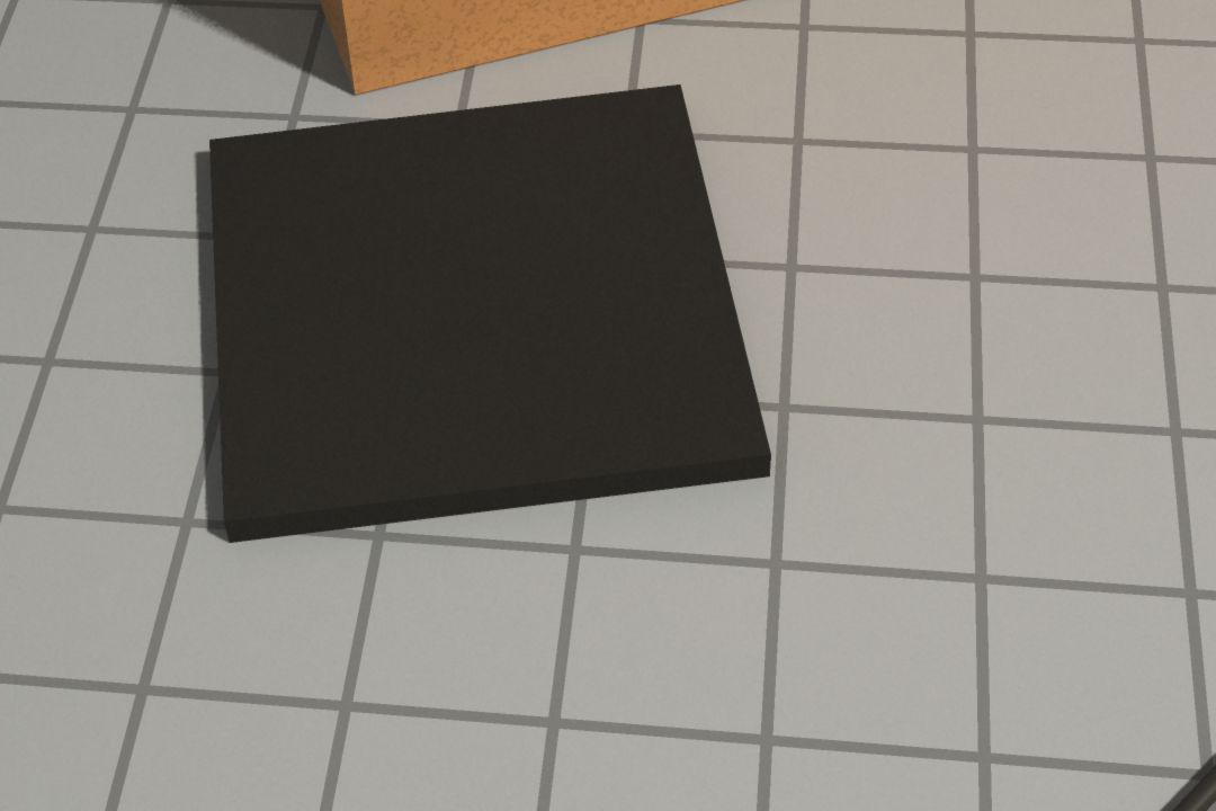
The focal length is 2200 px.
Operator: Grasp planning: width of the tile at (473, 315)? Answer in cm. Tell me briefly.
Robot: Around 10.6 centimetres, I'd say.
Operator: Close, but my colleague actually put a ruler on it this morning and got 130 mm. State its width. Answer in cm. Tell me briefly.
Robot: 13 centimetres
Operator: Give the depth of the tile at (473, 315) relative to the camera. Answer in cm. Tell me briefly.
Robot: The camera is 55.5 centimetres from the tile at (473, 315).
